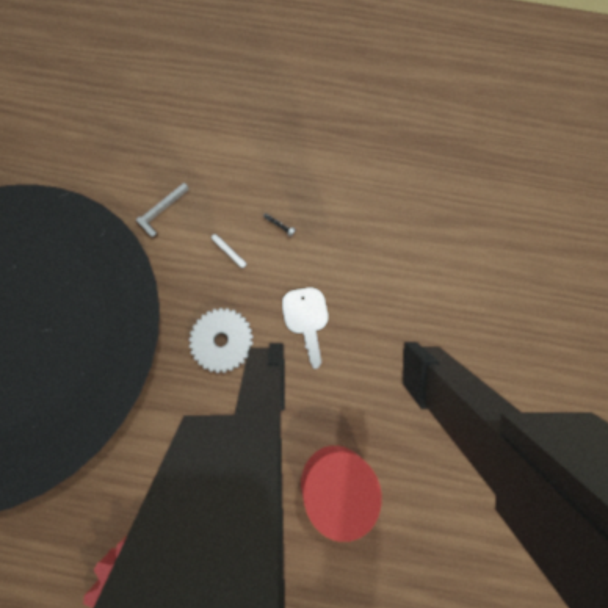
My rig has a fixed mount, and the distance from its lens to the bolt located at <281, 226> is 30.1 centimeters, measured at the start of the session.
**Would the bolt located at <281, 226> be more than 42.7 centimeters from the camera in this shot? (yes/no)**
no

